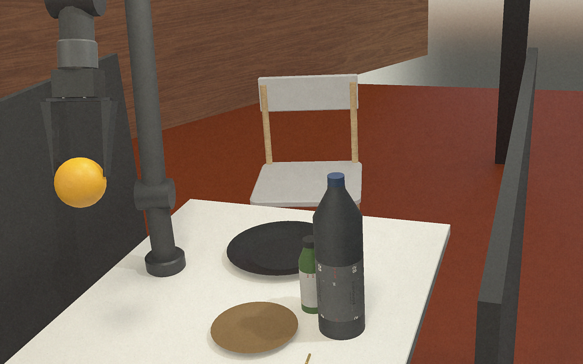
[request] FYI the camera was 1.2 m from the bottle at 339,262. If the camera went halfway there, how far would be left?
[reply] 0.6 m
